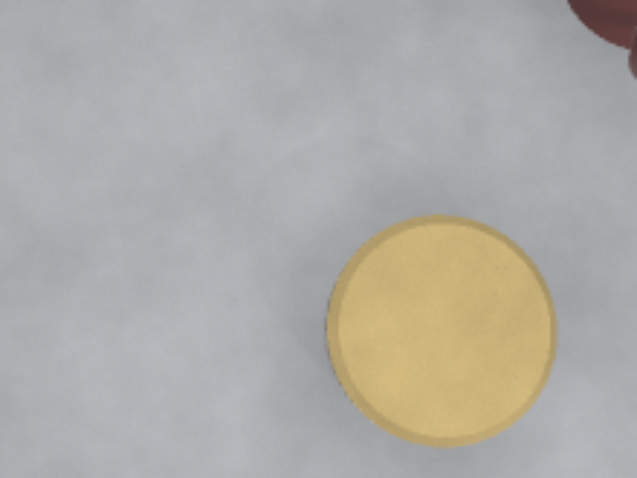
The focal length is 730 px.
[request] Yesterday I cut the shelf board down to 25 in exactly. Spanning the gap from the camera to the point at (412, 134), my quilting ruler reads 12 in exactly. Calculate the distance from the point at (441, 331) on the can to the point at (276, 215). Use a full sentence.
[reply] The distance from the point at (441, 331) on the can to the point at (276, 215) is 3.3 in.
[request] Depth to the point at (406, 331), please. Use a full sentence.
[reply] The distance from the camera to the point at (406, 331) is 10.2 in.
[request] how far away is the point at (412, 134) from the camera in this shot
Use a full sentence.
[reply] The z-distance from the camera to the point at (412, 134) is 12 in.
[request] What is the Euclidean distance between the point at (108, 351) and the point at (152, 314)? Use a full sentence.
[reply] A straight line from the point at (108, 351) to the point at (152, 314) would be 0.9 in long.
